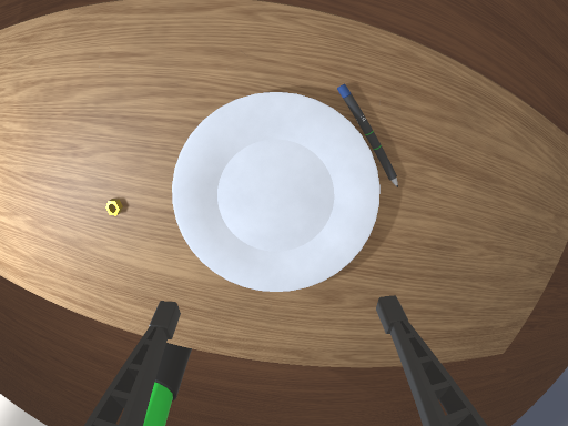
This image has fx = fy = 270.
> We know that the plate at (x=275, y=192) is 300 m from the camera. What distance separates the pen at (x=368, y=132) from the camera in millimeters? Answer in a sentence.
It's roughly 273 millimeters from the lens.
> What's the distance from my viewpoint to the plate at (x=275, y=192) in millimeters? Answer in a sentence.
It looks closer to 301 millimeters, so I'd double-check that 300 m.
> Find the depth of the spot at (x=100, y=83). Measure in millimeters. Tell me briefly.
Somewhere near 252 millimeters.
